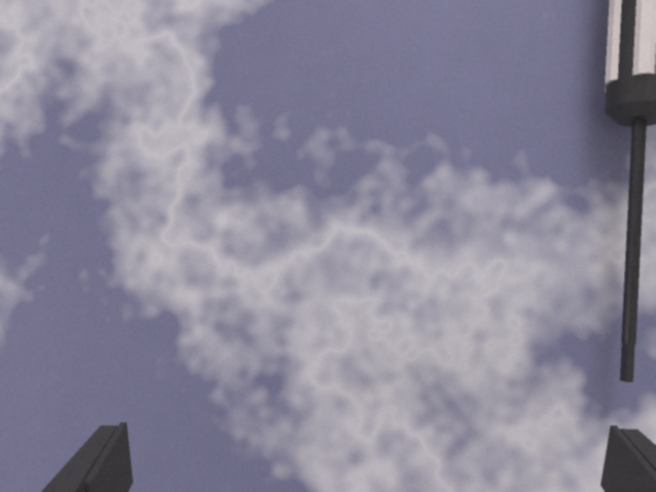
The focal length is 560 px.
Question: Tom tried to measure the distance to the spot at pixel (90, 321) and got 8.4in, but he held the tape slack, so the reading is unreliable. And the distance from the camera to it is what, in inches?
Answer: That's 6.6in.

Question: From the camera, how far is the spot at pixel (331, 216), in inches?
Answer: About 6.5in.

